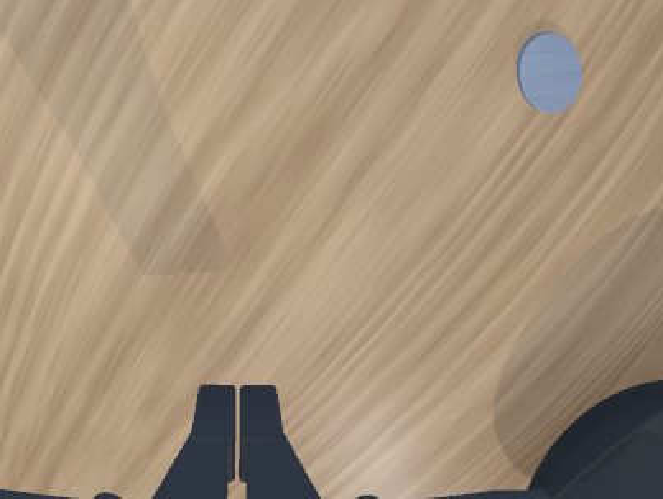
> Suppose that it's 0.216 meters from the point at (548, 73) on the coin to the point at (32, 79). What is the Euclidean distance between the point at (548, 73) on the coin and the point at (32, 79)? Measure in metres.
0.216
